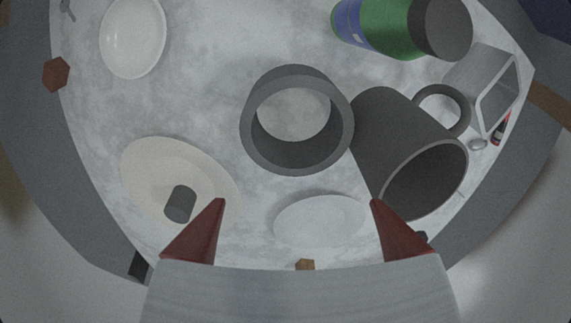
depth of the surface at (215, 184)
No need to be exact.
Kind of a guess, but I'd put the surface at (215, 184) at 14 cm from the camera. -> The surface at (215, 184) sits about 25 cm away.
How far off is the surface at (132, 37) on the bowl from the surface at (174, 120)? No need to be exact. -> Roughly 11 cm.
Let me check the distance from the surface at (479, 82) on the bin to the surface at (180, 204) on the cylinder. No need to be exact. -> Just about 37 cm.
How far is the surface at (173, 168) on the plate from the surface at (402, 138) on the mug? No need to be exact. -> approx 25 cm
